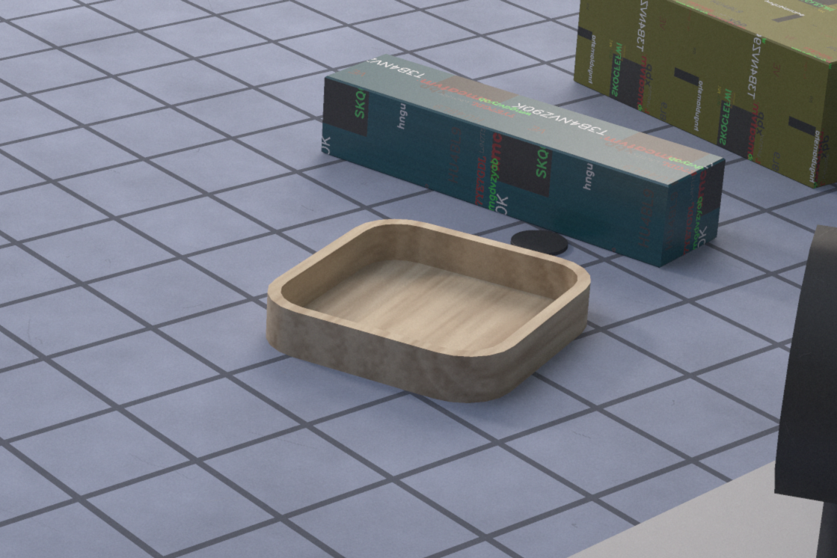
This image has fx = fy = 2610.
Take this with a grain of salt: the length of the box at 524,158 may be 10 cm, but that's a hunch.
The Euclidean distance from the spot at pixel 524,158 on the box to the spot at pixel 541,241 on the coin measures 3.9 cm.
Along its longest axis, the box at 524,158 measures 19.1 cm.
